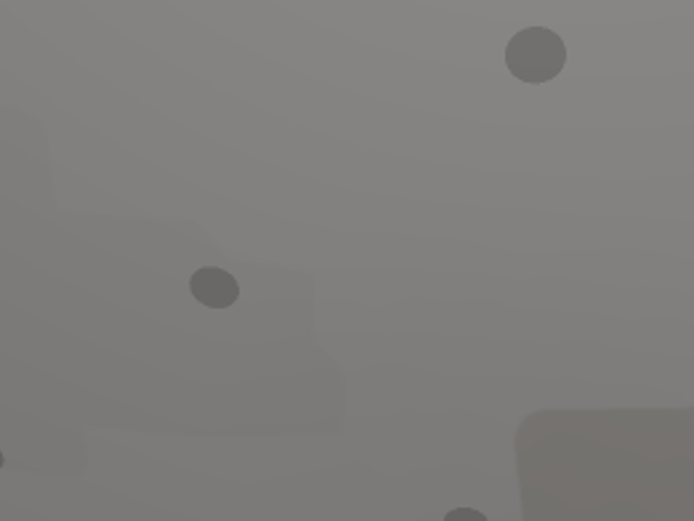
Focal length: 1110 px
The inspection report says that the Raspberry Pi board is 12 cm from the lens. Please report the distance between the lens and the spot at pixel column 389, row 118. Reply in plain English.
It's about 11 cm away.
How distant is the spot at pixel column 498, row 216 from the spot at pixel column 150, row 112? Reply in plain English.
4 cm
